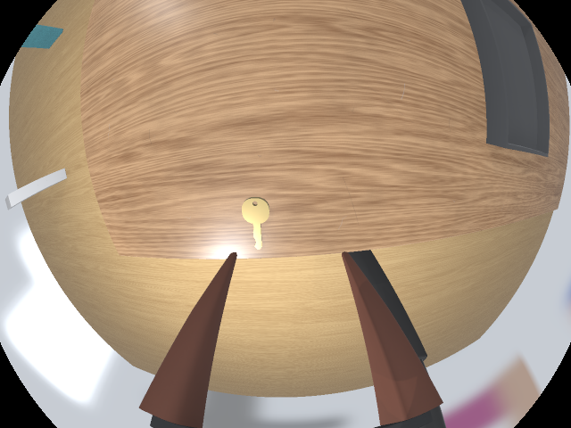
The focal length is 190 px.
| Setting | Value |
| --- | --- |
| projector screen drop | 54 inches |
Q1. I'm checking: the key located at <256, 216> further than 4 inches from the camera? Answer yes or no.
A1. yes

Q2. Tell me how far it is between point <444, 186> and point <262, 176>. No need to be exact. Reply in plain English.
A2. That's roughly 7 inches.

